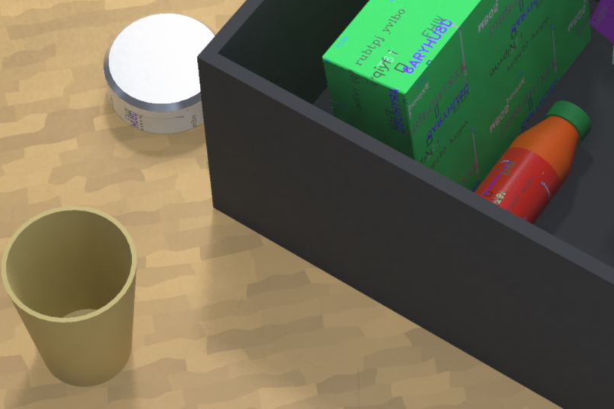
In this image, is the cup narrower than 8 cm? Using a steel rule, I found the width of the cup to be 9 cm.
no
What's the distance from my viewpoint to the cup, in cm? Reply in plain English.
The distance between the lens and the cup is 164 cm.
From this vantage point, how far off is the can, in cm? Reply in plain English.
Along the camera's viewing axis, the can is 175 cm out.
